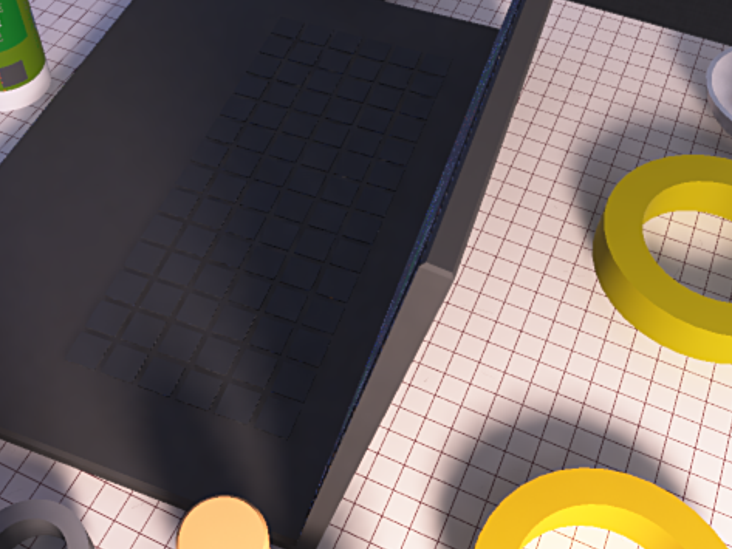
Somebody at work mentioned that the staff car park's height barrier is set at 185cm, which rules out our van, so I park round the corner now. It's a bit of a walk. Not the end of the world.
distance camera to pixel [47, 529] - 37cm.
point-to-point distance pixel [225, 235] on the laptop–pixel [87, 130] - 11.1cm.
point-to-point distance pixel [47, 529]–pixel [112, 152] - 20.8cm.
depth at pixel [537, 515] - 36.8cm.
